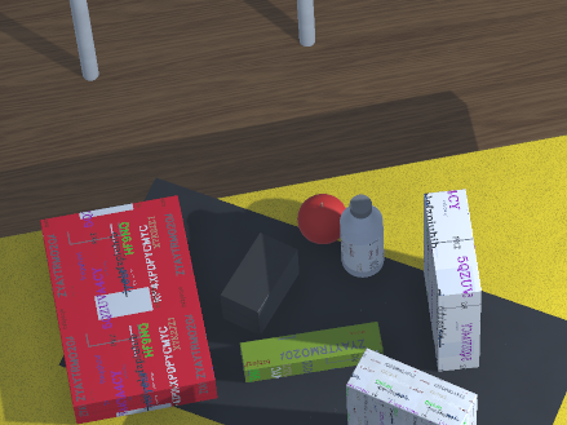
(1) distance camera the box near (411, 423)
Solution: around 3.93 meters
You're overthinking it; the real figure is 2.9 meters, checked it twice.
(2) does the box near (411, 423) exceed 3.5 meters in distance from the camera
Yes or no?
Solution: no
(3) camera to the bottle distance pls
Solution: around 3.05 meters
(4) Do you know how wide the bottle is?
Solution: around 0.04 meters
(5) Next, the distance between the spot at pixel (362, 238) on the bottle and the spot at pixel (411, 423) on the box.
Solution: around 0.24 meters
